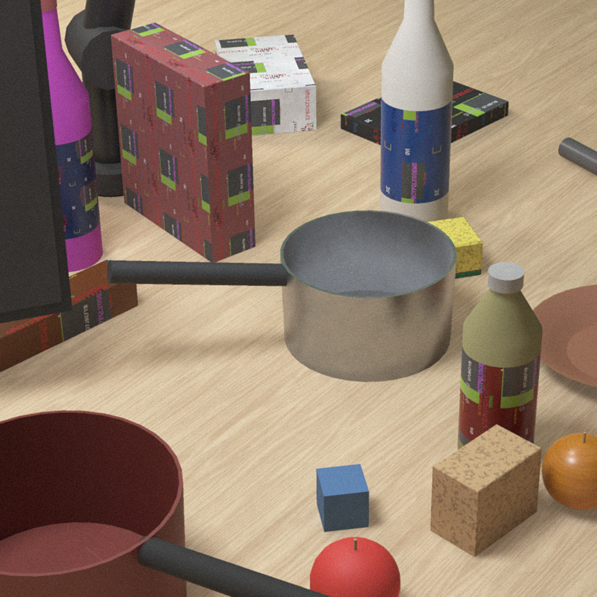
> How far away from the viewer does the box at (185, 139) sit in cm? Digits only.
167
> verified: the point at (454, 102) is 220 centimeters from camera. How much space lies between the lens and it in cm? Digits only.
220
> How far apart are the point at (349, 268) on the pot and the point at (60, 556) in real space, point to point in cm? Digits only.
53
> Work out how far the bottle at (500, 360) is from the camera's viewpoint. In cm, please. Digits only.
147
